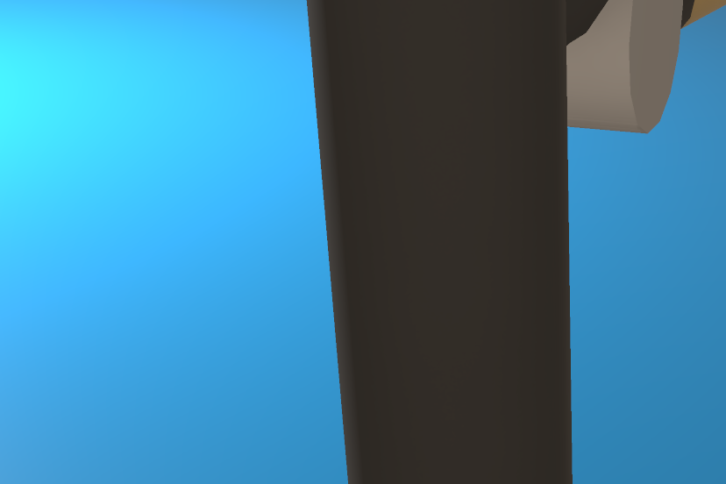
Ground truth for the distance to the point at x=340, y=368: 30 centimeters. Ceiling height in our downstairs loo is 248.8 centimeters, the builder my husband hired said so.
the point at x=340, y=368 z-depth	30 centimeters
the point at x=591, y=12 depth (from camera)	40.3 centimeters
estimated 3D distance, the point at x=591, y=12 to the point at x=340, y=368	14.5 centimeters
